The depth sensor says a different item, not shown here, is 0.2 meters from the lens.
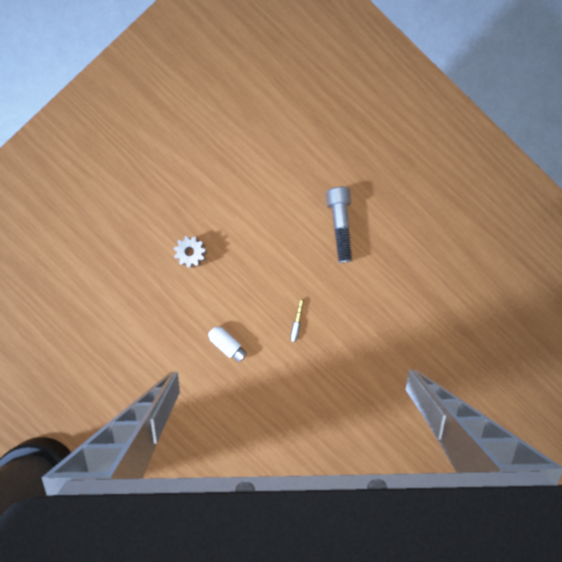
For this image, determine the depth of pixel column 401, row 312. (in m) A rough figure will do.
0.4

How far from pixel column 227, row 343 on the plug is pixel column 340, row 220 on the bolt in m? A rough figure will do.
0.21

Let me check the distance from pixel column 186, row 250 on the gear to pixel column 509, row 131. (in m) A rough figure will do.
1.71

